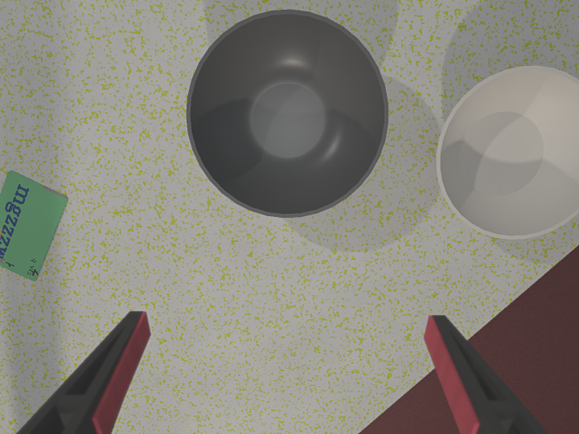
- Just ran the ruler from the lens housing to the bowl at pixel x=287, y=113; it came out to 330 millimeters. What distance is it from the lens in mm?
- 330 millimeters.
